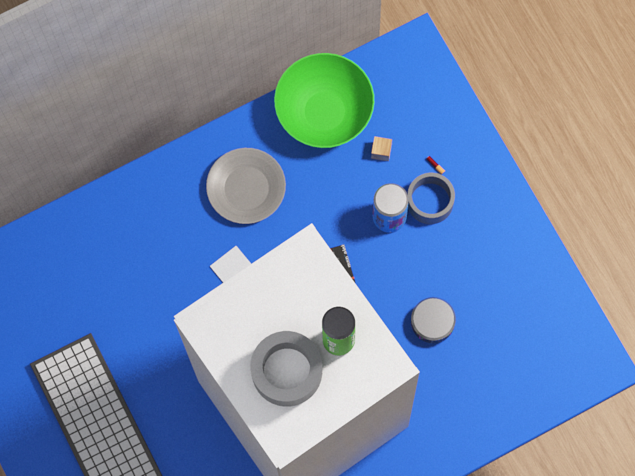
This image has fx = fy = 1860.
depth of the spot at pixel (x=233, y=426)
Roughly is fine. 341 centimetres, roughly.
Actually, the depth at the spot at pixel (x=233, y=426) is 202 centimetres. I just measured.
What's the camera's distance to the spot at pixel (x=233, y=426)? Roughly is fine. Depth: 202 centimetres.
